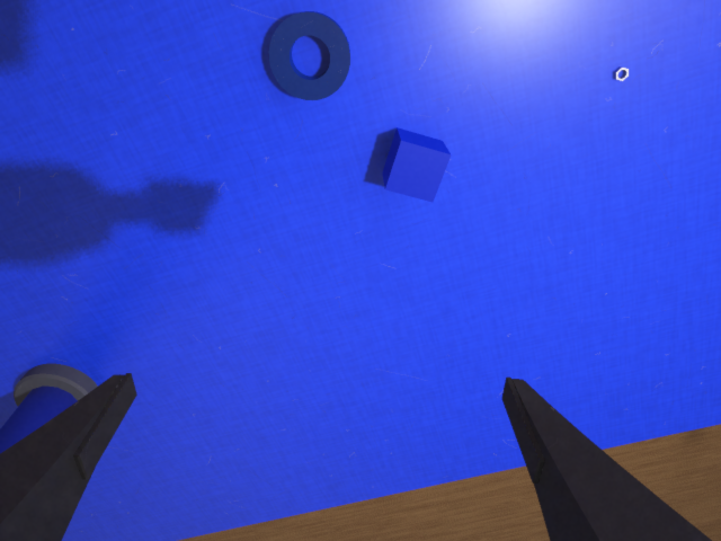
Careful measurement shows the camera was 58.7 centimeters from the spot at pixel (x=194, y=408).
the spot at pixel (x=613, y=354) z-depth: 55.5 centimeters
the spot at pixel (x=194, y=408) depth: 58.7 centimeters
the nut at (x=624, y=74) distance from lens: 40.1 centimeters
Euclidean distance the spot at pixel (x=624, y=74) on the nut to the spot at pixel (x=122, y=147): 43.5 centimeters
